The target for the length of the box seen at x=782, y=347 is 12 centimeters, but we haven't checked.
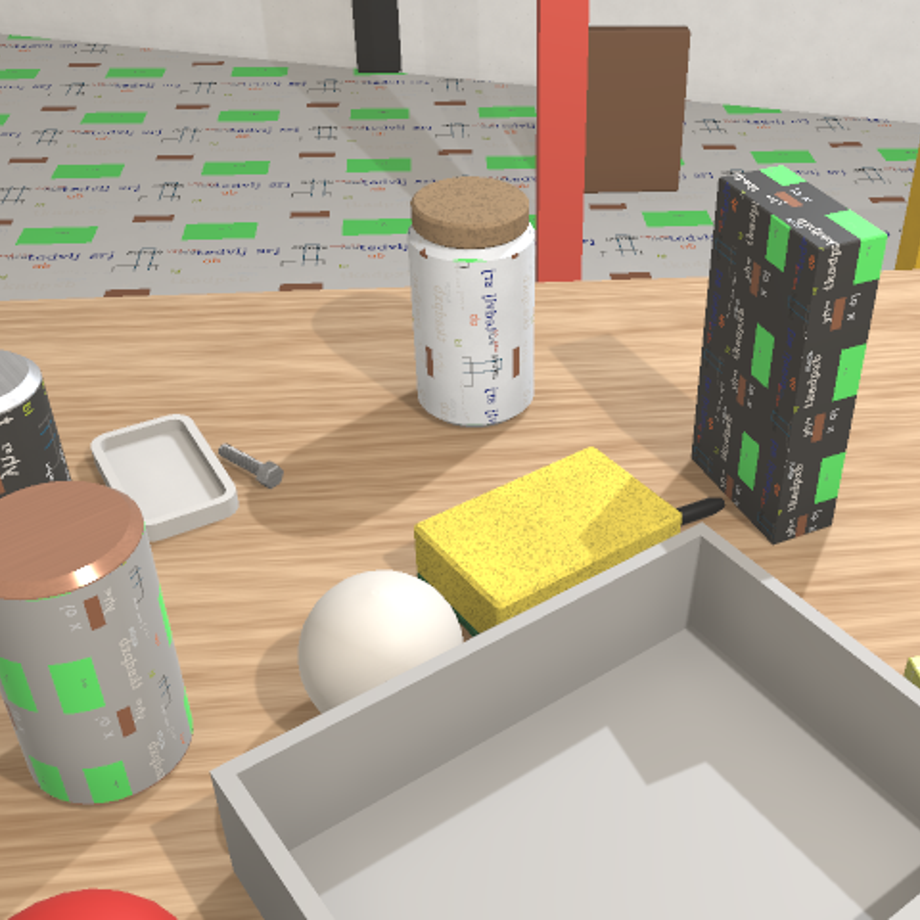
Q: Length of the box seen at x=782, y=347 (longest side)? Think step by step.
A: Distance ≈ 61.8 cm
Edge pixels: (769, 541), (805, 180)
Apparent size = √((805 − 769)² + (541 − 180)²) = 363 px
Focal length ≈ 1220 px
Real size = distance × apparent size ÷ focal length = 61.8 × 363 ÷ 1220 = 18.4 cm
